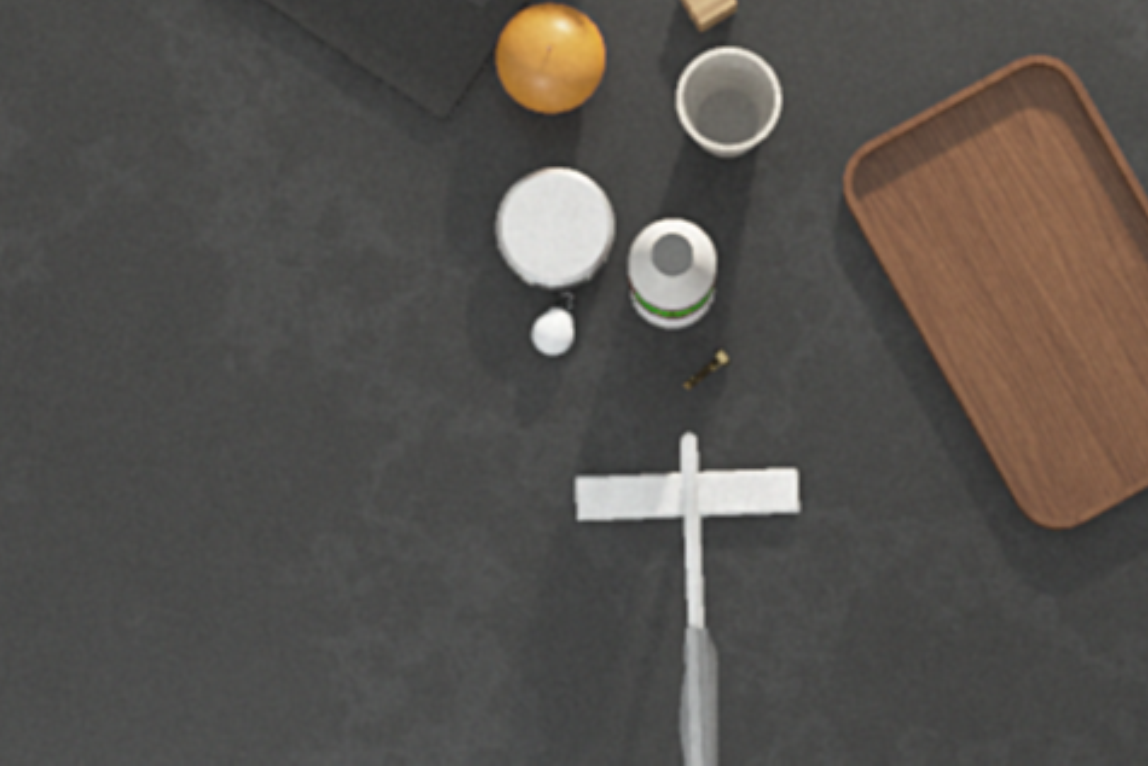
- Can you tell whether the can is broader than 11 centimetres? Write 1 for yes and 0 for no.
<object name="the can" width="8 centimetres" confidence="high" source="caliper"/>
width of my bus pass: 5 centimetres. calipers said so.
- 0
